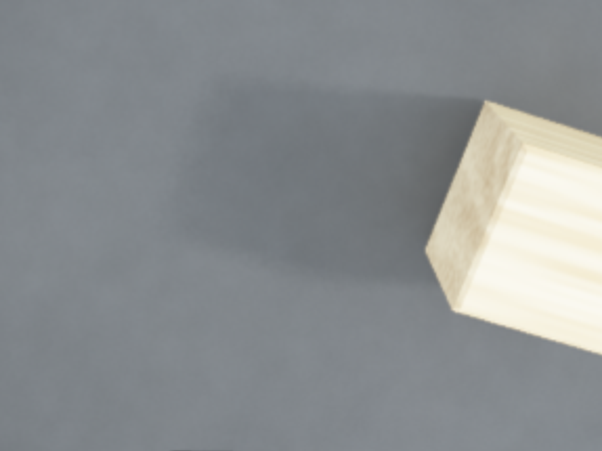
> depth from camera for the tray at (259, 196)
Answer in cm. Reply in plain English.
Roughly 20.5 cm from the viewpoint.
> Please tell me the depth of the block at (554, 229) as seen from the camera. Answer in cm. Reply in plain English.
18 cm, roughly.
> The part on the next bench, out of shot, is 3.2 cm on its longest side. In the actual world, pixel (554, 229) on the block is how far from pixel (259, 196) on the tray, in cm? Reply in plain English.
About 5.2 cm, straight-line.
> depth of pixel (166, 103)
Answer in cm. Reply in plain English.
Roughly 19.8 cm.
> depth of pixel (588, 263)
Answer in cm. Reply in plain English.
Close to 18.2 cm.
